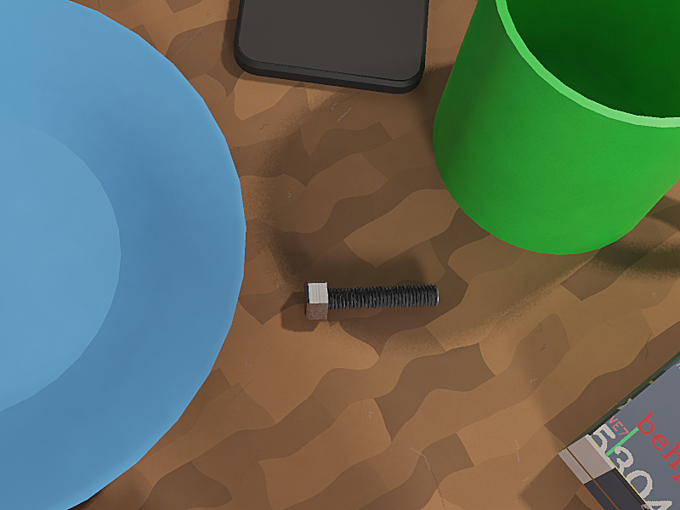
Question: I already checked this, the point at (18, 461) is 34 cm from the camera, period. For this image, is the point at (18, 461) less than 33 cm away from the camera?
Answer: No

